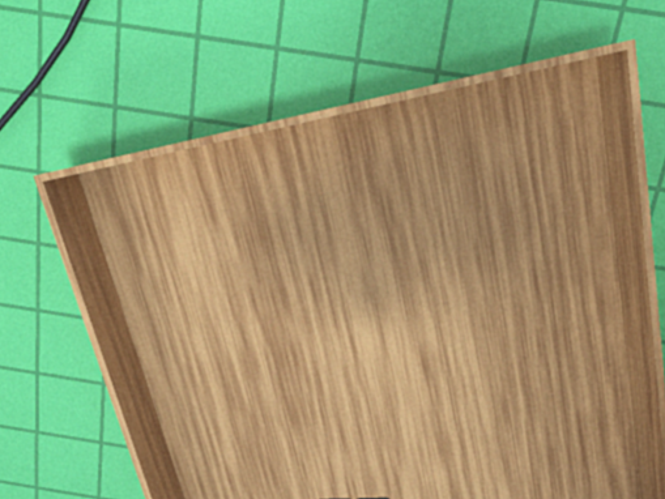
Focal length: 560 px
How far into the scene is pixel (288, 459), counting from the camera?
276 millimetres.
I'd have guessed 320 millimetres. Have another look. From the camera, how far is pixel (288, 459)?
276 millimetres.
